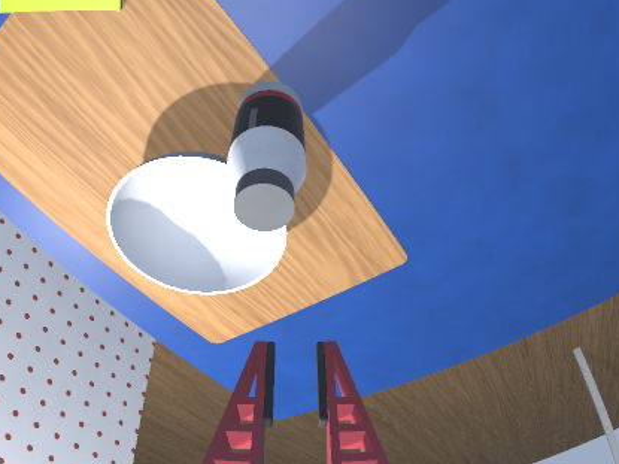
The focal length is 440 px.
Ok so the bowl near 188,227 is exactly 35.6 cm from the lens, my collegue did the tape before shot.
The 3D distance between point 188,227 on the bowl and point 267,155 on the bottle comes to 16.2 cm.
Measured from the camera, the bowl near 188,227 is 35.6 cm away.
